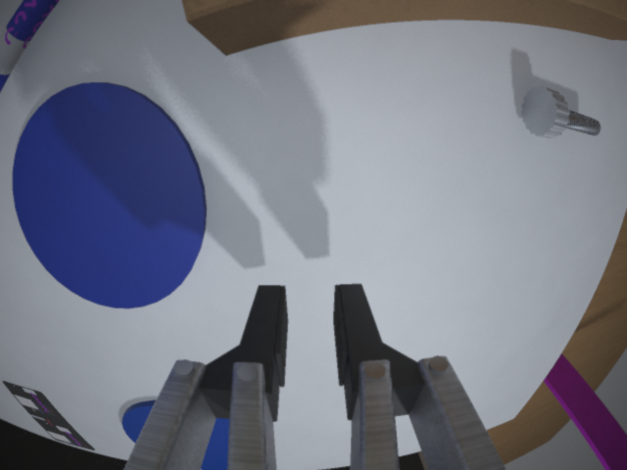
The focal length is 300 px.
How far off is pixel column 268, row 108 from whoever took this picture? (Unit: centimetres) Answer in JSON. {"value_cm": 8.3}
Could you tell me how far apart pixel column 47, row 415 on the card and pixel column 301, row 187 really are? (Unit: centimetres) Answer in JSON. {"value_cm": 26.5}
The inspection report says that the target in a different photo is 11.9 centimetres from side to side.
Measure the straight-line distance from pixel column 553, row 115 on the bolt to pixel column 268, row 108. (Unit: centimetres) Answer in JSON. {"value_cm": 9.6}
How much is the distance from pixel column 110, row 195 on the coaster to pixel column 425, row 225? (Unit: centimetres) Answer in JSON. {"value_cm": 11.1}
